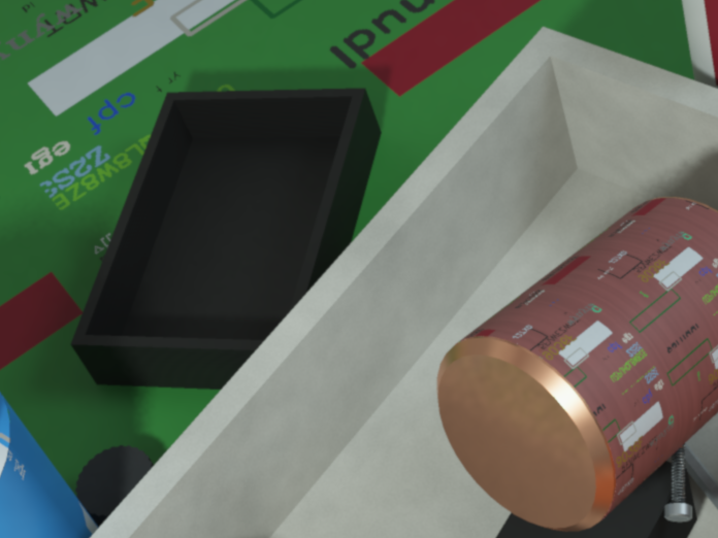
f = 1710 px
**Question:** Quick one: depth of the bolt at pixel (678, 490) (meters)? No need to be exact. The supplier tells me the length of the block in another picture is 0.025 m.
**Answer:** 0.61

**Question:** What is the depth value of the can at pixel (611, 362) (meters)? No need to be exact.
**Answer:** 0.54

